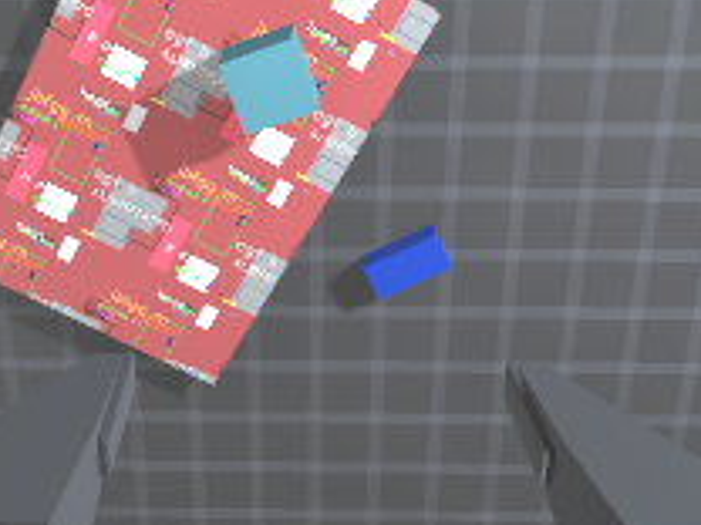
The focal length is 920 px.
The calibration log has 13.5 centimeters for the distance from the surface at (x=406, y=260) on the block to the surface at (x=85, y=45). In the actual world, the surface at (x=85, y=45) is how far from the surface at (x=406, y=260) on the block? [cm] 13.5
